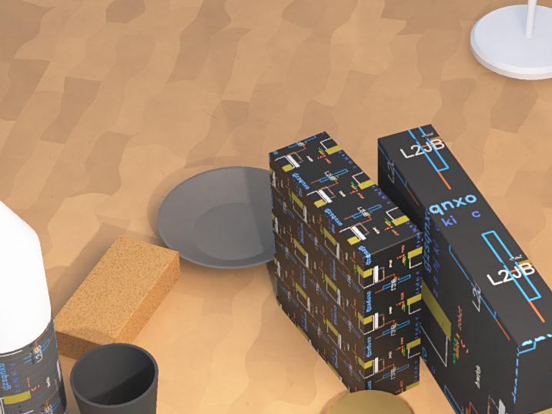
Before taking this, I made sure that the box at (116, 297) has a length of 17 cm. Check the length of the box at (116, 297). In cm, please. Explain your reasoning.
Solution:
Actual span = 17.0 cm (given)
So the length is 17.0 cm.
